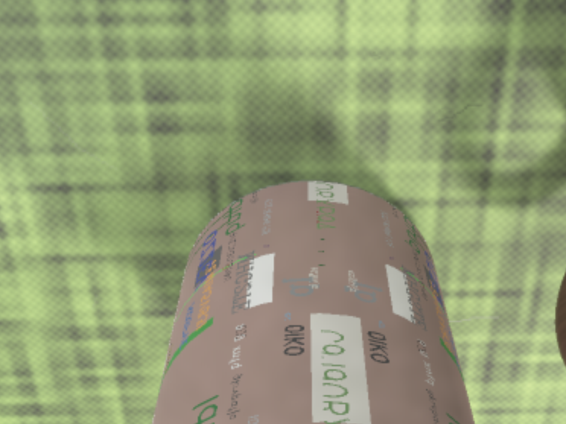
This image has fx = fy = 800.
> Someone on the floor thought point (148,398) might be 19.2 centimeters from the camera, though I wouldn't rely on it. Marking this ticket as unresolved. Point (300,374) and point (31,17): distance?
11.3 centimeters.
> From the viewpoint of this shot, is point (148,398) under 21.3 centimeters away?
No.
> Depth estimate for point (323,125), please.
21.3 centimeters.
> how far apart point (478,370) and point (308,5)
13 centimeters.
